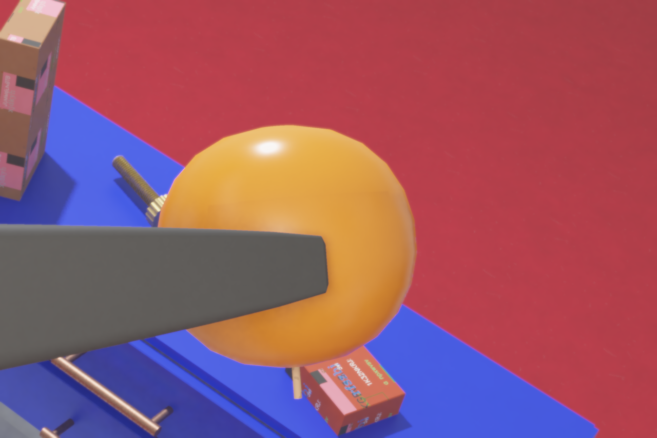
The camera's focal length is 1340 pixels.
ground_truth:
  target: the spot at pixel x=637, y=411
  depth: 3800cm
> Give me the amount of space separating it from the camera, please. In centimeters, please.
It looks closer to 213.5cm, so I'd double-check that 3800cm.
